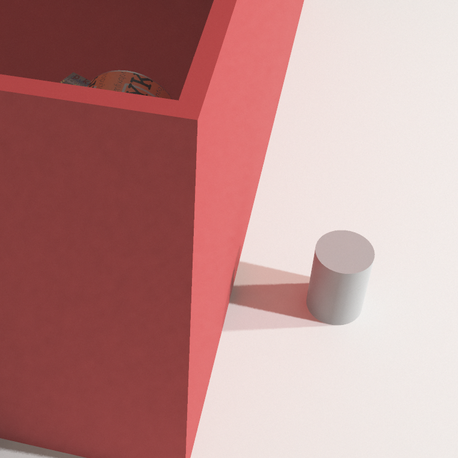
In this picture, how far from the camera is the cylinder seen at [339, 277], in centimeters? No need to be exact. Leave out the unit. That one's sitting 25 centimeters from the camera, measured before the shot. 25
